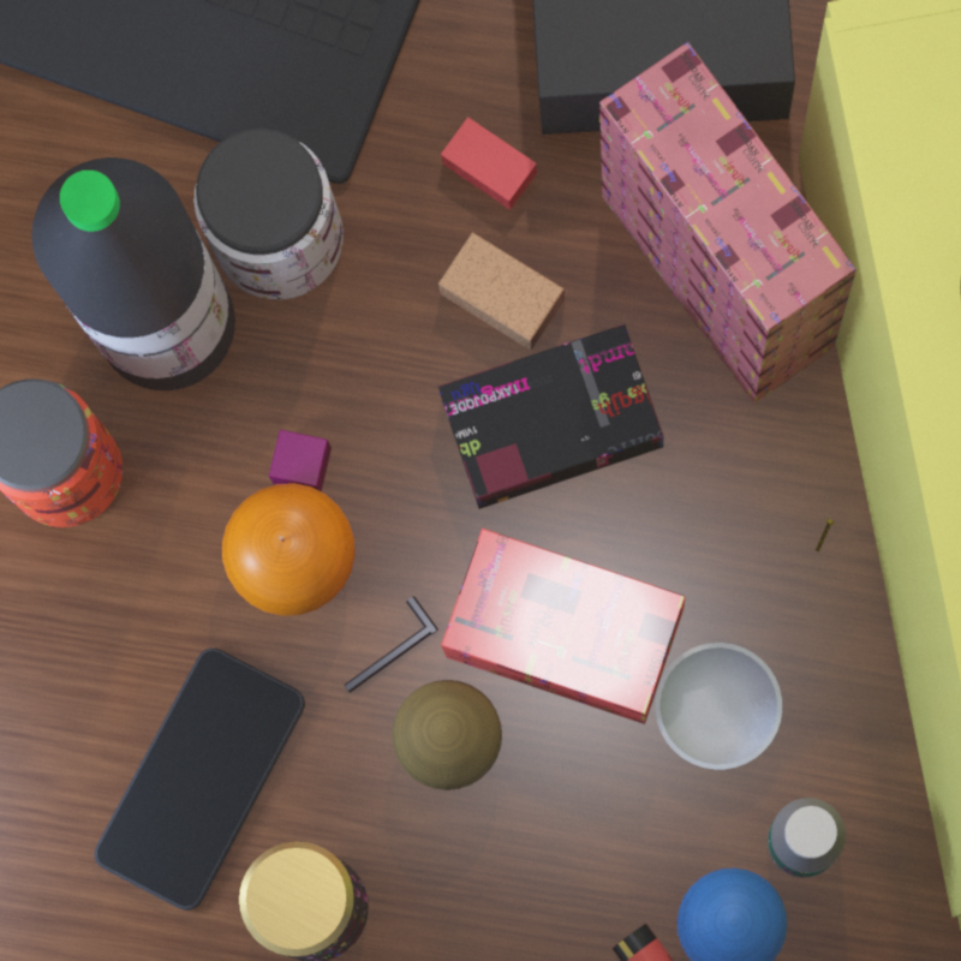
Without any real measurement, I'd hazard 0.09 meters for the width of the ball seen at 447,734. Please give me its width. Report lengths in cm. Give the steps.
Depth ≈ 201.2 cm
Opposite edges: (408, 696), (485, 772)
Size in pixels = √((485 - 408)² + (772 - 696)²) = 108 px
Focal length ≈ 3340 px
True size = depth · size in pixels / focal length = 201.2 · 108 / 3340 = 6.5 cm
